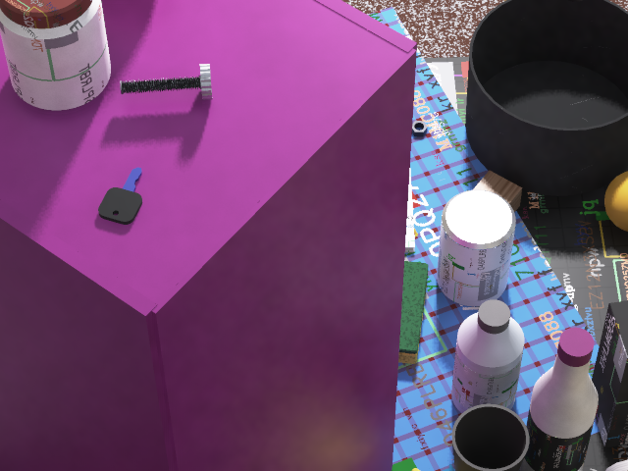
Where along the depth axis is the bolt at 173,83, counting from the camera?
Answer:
~120.5 centimeters
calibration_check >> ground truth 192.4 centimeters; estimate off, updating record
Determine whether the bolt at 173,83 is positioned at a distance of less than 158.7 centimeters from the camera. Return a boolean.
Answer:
False
